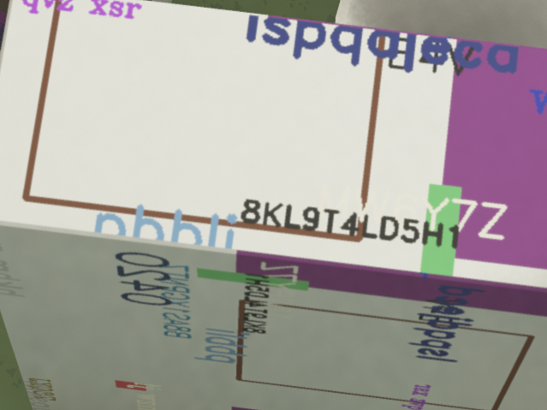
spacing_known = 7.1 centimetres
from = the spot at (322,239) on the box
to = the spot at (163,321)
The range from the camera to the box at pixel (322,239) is 47.6 centimetres.
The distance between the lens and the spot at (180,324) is 53.4 centimetres.
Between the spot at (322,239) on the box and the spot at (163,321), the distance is 7.1 centimetres.
